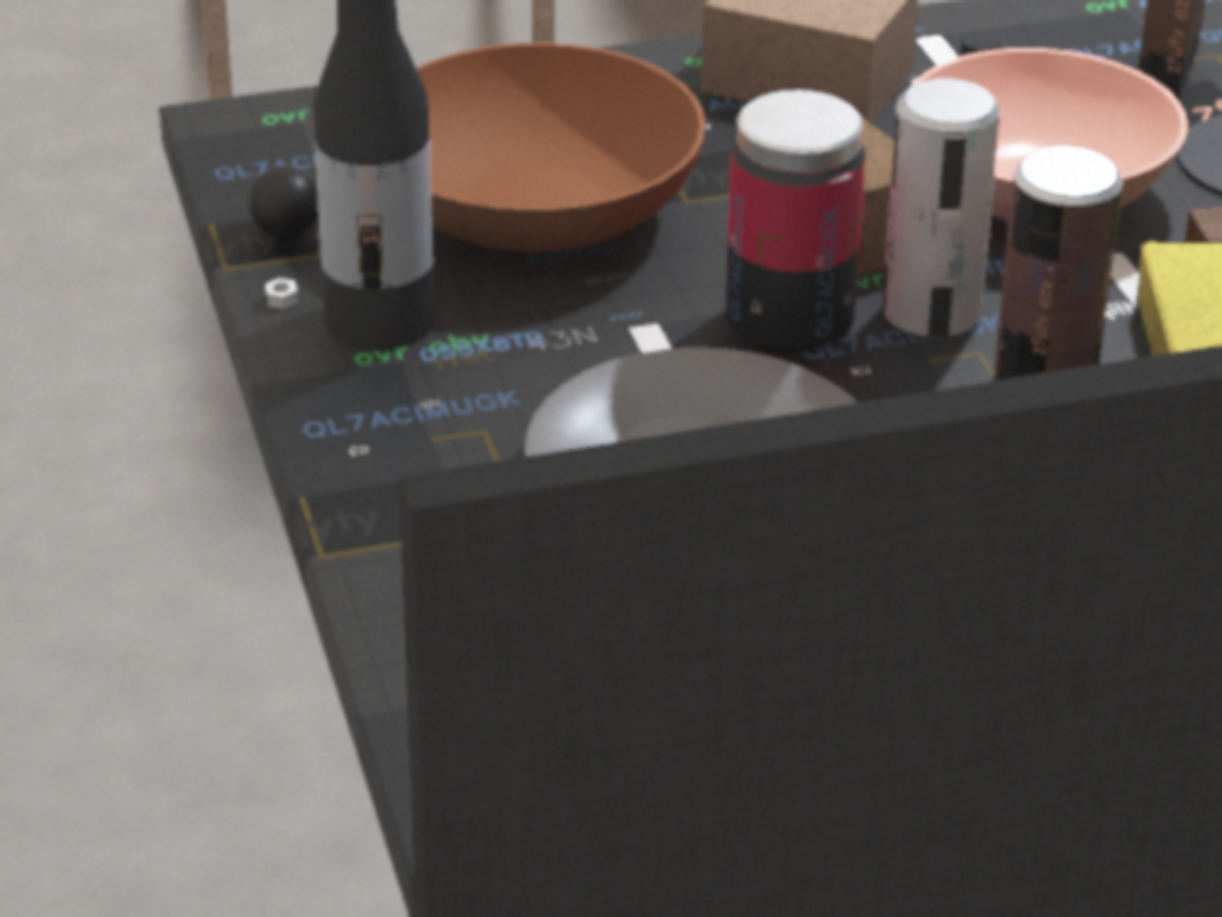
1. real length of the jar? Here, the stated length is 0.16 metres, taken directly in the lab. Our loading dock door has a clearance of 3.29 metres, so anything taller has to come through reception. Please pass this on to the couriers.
0.16 metres
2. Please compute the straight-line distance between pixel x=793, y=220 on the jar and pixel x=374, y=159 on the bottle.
Approximately 0.26 metres
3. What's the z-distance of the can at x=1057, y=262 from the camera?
Approximately 1.65 metres
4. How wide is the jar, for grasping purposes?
Approximately 0.08 metres
